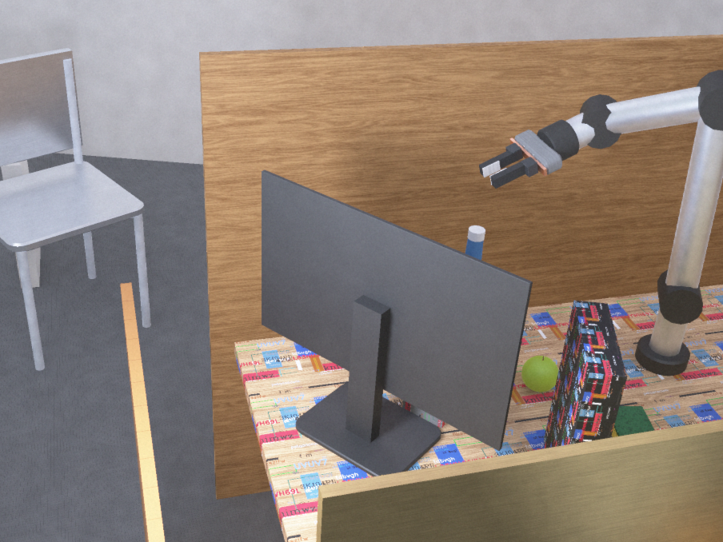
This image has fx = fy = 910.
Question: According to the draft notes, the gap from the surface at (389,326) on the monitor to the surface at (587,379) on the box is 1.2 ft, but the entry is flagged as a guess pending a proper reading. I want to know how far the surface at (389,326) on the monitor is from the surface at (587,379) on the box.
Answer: 1.1 ft.

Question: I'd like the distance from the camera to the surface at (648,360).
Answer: 5.9 ft.

